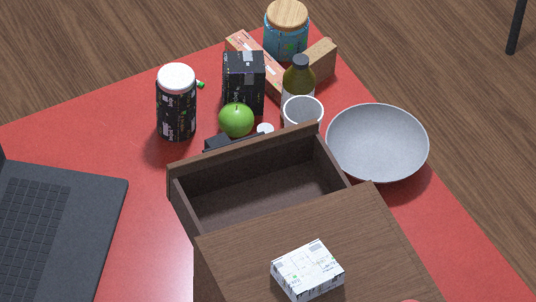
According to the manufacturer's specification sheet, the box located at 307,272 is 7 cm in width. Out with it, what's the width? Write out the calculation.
Real size = 7.0 cm (from the question)
There's nothing to calculate: the width is 7.0 cm.
